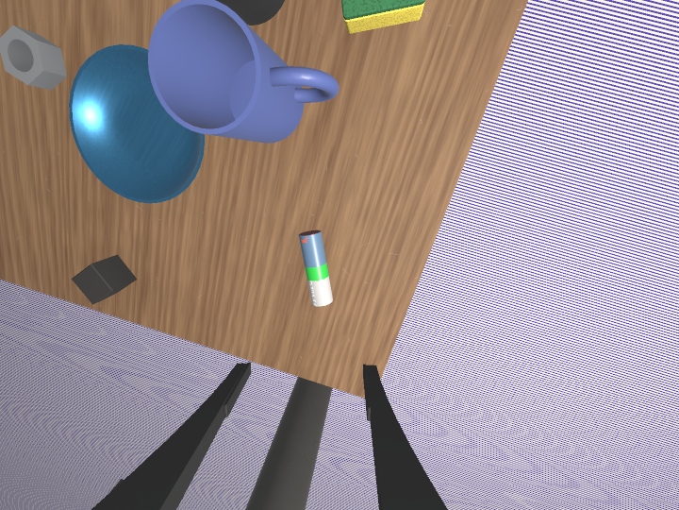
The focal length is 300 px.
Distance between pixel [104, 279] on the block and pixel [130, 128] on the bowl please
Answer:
Estimated: 14.7cm.
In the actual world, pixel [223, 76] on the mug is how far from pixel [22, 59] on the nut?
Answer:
My estimate is 19.4cm.
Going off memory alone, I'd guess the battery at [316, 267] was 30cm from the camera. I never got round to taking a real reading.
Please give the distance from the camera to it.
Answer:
I'd estimate 27.7cm.
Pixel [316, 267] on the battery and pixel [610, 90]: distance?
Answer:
The distance is about 104.6cm.
